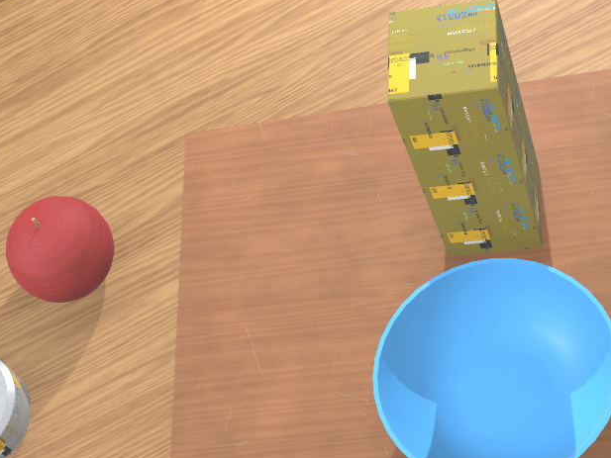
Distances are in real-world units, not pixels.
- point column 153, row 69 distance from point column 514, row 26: 11 in
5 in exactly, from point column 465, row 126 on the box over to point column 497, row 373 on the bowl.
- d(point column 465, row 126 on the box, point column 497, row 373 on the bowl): 5 in
